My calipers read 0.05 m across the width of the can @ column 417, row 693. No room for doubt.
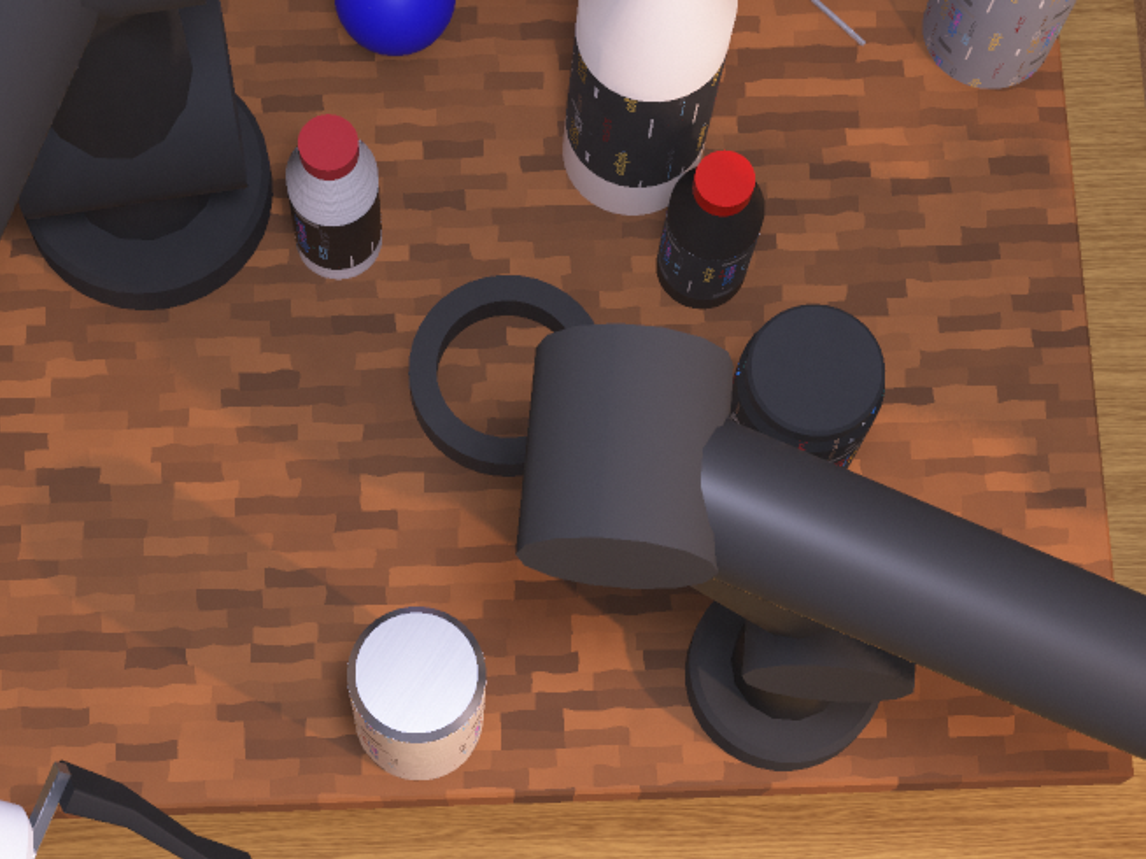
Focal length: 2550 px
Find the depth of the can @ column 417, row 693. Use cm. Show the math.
Physical span ~ 5.0 cm (your figure)
Opposite edges: (349, 693), (484, 693)
Span in pixels = 484 - 349 = 135 px
Distance = focal length * physical span / span in pixels = 2550 * 5.0 / 135 = 94.4 cm
